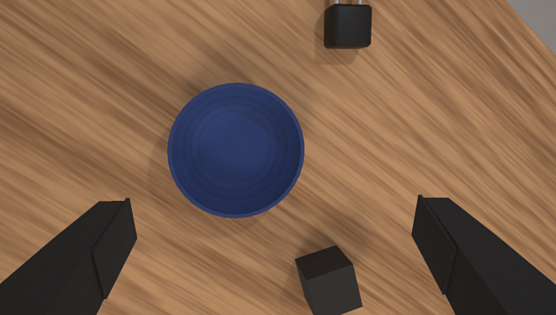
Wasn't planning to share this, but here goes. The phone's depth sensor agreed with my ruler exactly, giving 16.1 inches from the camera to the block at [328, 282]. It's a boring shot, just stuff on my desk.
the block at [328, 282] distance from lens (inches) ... 16.1
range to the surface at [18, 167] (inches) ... 14.9
